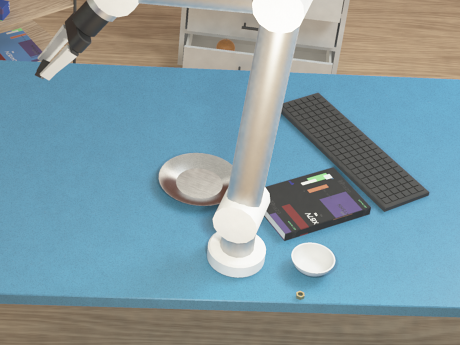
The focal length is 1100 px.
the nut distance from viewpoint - 224 cm
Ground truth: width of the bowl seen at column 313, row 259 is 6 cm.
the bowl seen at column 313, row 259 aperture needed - 6 cm
